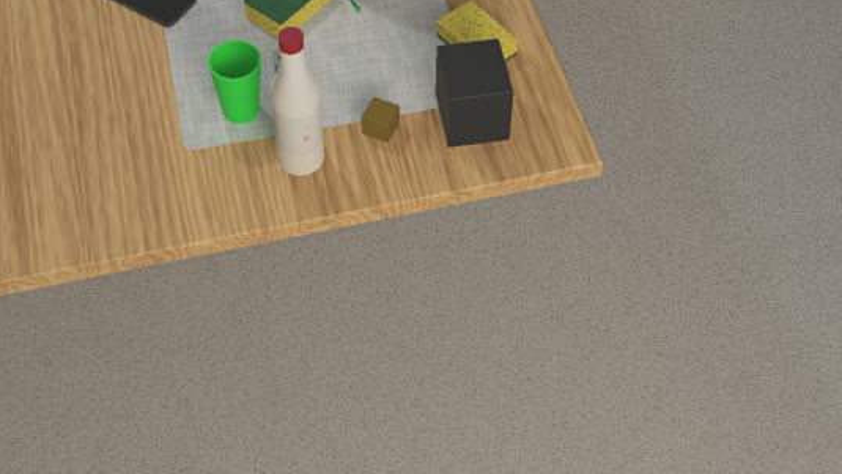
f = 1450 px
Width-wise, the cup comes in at 6 cm.
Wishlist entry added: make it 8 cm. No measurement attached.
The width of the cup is 6 cm.
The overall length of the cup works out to 11 cm.
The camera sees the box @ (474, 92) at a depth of 181 cm.
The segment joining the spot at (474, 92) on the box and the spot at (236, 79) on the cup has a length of 30 cm.
